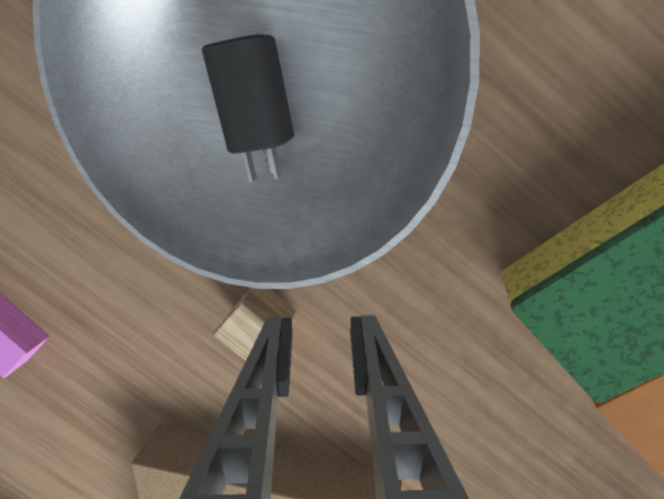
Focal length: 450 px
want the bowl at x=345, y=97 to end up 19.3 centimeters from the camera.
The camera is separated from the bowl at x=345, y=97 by 21.5 centimeters.
